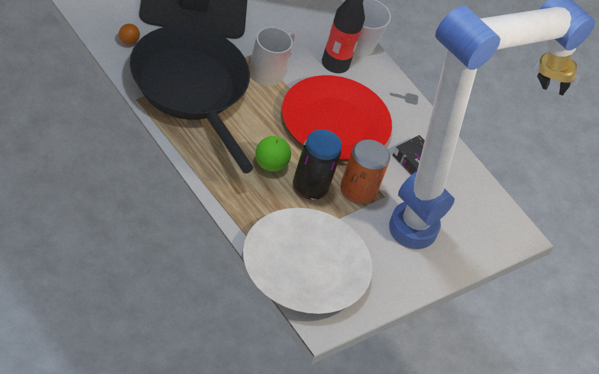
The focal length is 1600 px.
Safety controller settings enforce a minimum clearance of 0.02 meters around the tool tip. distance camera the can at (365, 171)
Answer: 3.01 meters
